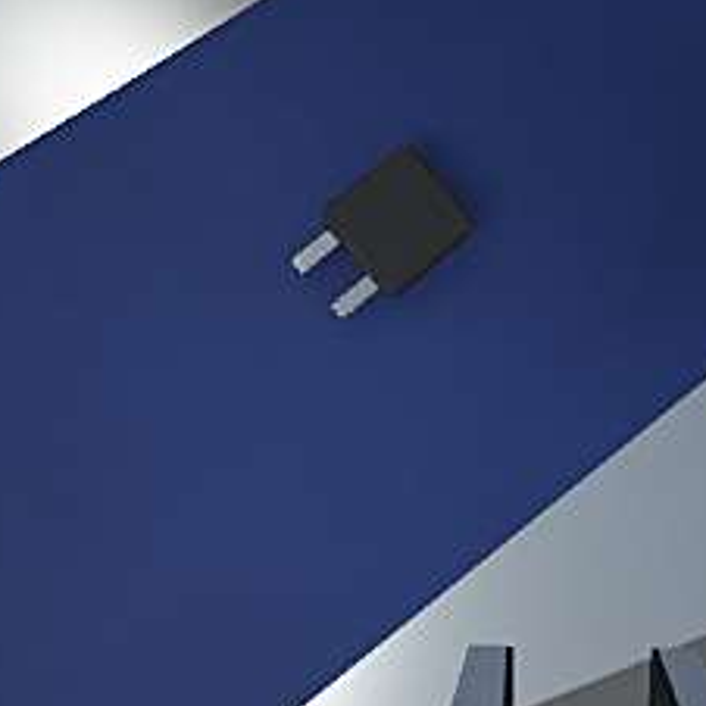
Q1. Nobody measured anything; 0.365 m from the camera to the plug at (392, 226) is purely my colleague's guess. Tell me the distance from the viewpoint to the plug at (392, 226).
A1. 0.262 m from the camera.

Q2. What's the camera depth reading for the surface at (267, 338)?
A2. About 0.28 m from the camera.

